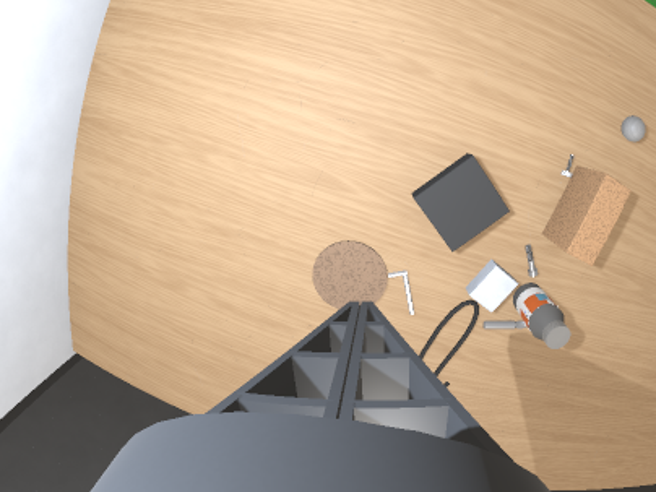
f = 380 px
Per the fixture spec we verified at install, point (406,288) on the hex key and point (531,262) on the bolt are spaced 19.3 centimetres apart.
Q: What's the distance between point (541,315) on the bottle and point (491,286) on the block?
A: ~8.8 centimetres.
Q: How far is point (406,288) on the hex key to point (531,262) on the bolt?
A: 19.3 centimetres.
